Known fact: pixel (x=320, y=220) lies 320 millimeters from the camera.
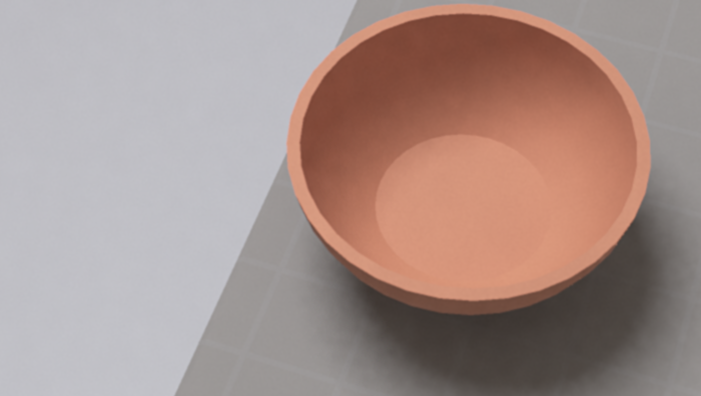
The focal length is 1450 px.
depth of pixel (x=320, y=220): 320 millimeters
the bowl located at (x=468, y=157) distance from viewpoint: 361 millimeters
